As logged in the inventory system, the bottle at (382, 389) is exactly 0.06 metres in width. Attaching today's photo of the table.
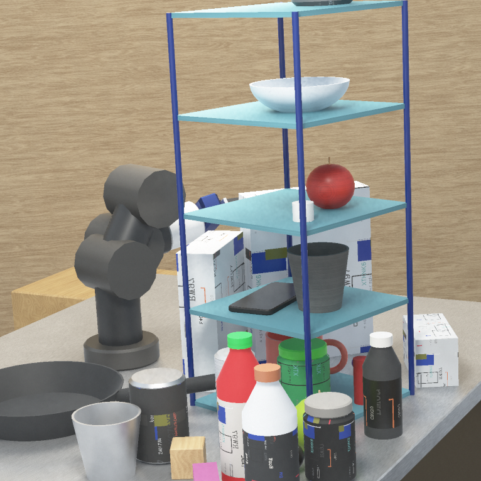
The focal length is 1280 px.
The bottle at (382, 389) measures 0.06 metres across.
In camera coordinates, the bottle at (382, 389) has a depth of 2.01 metres.
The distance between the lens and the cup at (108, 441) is 1.89 metres.
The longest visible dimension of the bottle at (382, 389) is 0.17 metres.
